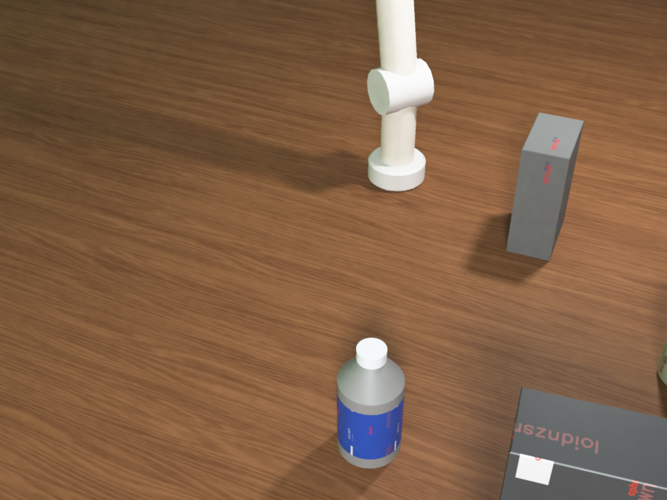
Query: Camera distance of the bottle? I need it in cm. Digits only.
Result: 81.8
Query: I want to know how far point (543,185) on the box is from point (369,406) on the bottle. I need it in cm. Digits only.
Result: 41.7
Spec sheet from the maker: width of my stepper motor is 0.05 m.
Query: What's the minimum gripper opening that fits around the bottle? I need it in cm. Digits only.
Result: 6.6
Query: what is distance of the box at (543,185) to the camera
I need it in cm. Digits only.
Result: 107.3
